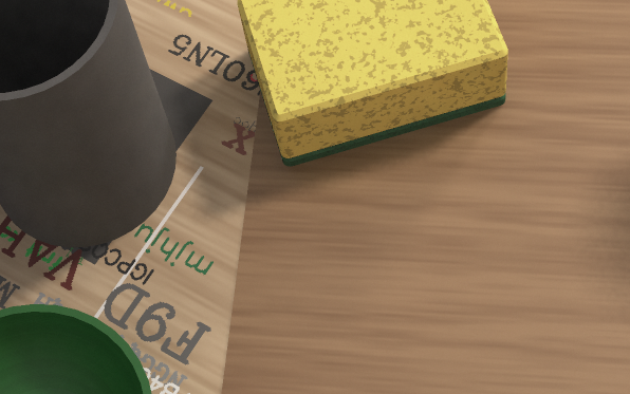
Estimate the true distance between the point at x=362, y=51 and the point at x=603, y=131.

~0.102 m

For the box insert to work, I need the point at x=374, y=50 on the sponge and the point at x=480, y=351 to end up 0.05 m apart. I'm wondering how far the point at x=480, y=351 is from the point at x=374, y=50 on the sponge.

~0.12 m

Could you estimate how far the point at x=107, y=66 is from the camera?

~0.493 m

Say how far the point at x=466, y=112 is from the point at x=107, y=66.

~0.161 m

